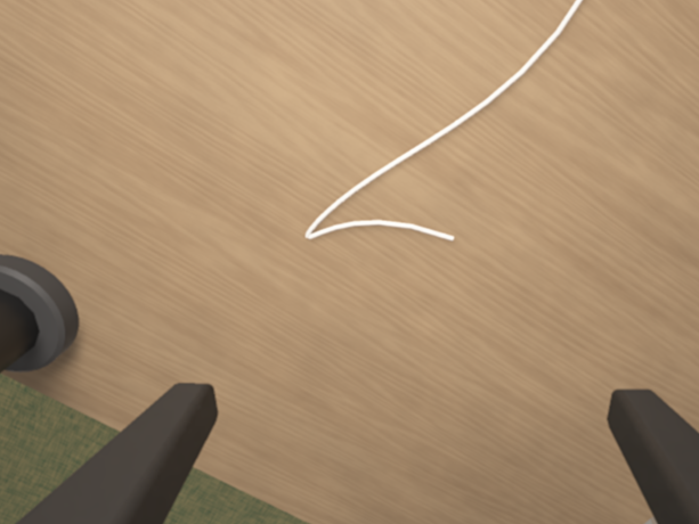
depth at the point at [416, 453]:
0.429 m
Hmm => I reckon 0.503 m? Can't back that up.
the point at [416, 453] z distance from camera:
0.429 m
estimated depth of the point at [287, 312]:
0.39 m
